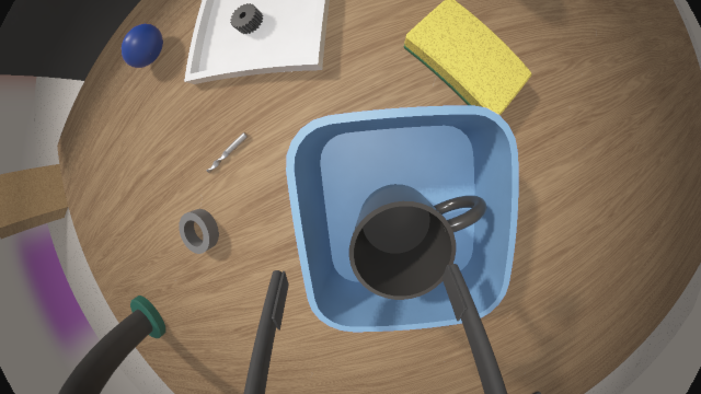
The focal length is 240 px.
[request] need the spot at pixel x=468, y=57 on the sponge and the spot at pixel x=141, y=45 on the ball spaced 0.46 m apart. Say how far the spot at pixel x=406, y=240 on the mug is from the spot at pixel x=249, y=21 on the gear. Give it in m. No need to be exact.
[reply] ~0.27 m
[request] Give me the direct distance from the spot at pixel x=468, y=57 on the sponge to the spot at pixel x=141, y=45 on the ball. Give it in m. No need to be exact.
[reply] ~0.36 m
